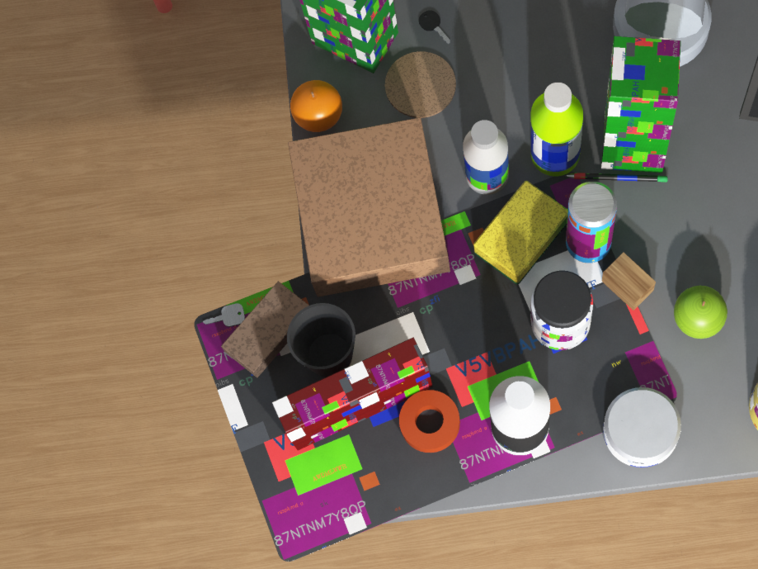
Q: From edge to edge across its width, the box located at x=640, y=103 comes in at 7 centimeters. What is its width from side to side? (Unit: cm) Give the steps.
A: Actual size ≈ 7.0 cm (as stated)
There's nothing to calculate: the width is 7.0 cm.
